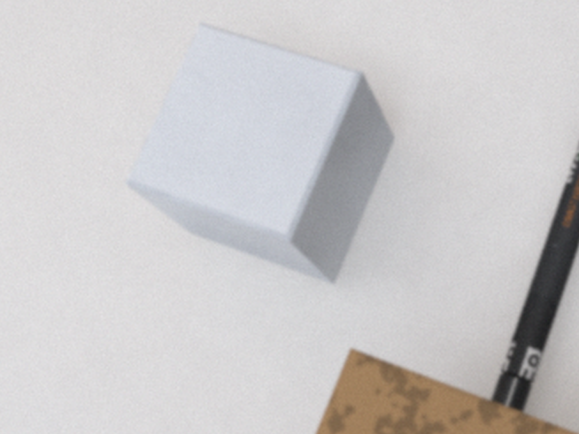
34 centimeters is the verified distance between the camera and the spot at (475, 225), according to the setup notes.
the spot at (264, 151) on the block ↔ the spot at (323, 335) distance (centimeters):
7
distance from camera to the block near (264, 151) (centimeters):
31
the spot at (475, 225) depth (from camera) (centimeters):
34
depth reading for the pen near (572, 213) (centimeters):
32
